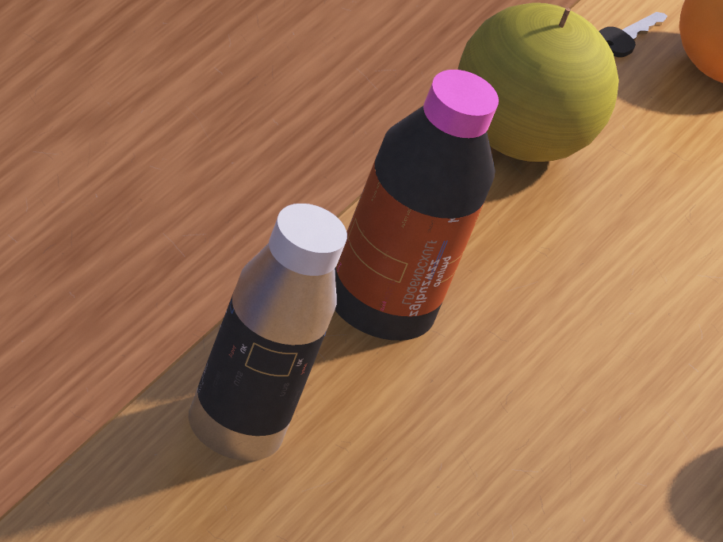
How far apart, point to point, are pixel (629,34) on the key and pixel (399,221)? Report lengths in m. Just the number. 0.3
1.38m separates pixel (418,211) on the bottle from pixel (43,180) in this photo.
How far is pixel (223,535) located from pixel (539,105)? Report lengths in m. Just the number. 0.34
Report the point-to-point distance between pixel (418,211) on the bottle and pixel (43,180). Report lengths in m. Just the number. 1.38
